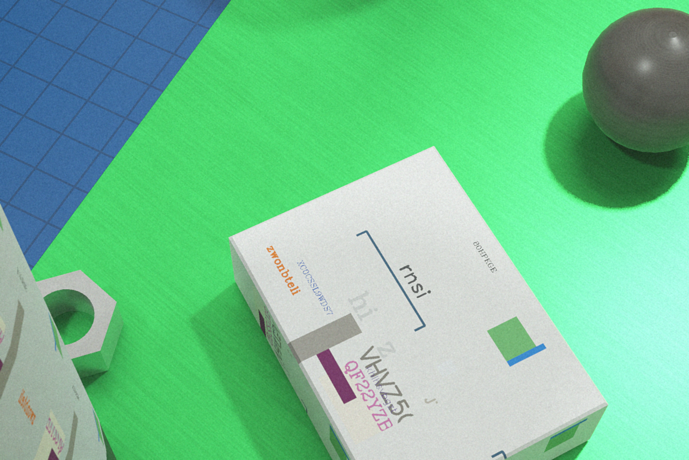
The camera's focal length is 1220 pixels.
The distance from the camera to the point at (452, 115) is 15 in.
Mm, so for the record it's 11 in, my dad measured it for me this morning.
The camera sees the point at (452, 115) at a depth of 11 in.
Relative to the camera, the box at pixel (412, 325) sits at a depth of 9 in.
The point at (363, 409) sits 9 in from the camera.
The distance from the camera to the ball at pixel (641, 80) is 10 in.
